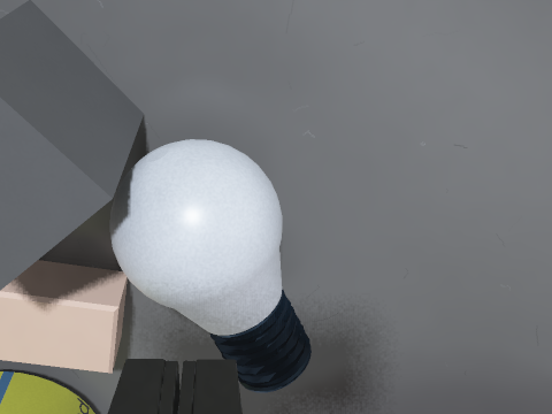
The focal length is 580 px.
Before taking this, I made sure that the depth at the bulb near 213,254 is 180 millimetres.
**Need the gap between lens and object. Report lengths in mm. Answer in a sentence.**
The depth is 180 millimetres.

